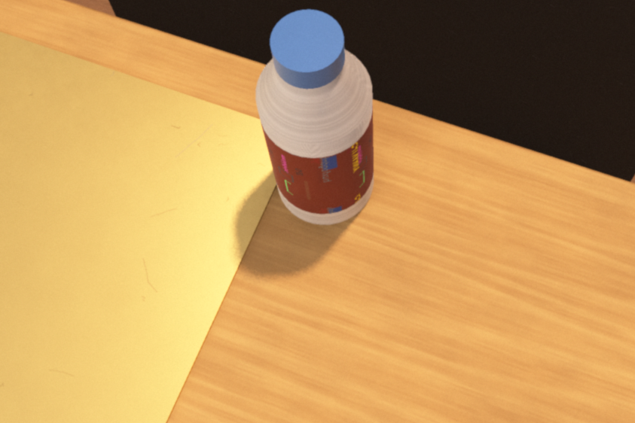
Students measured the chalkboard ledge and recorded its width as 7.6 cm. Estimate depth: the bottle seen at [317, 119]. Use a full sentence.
The scene depth at the bottle seen at [317, 119] is 38.4 cm.
